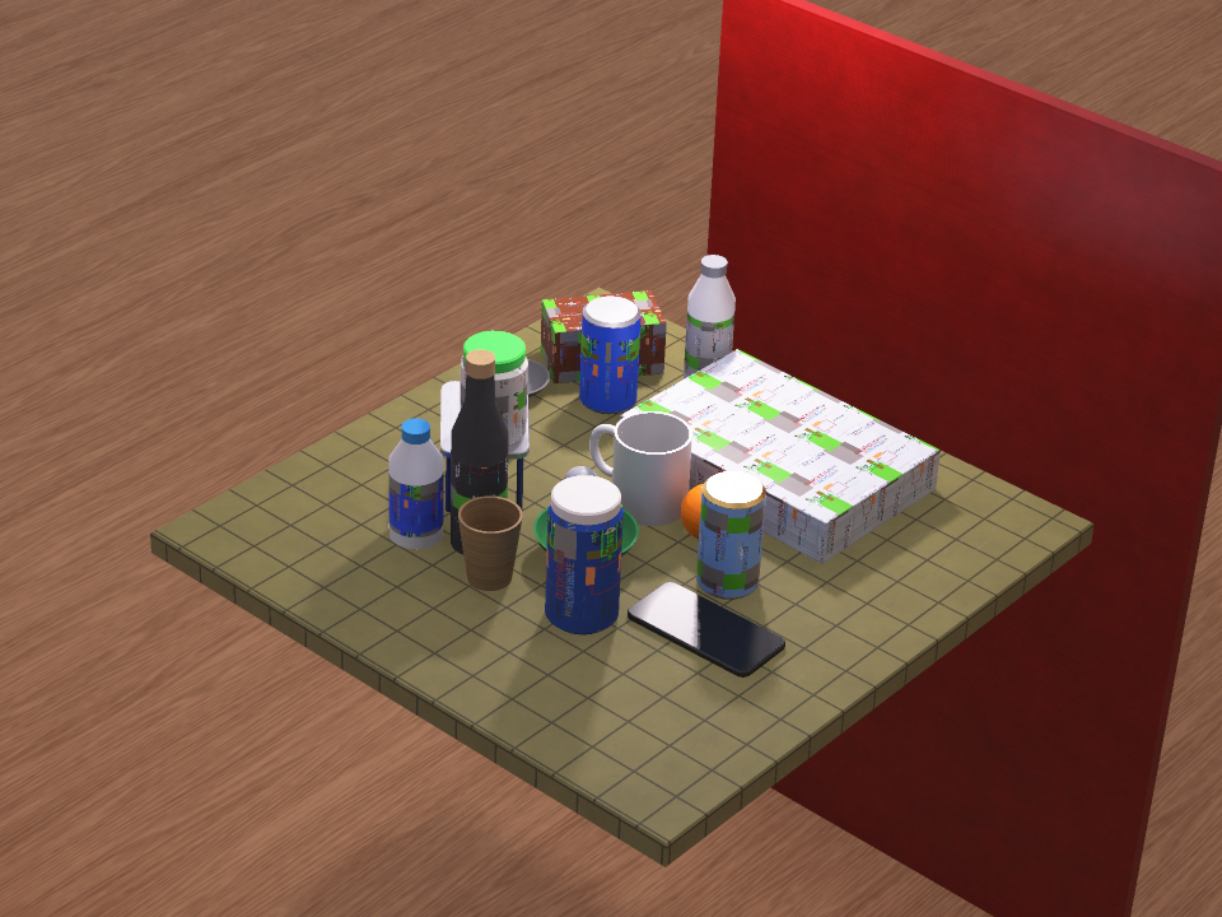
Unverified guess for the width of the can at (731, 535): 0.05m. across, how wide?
0.06m
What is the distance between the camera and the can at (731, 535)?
2.91m
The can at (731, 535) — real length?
0.13m
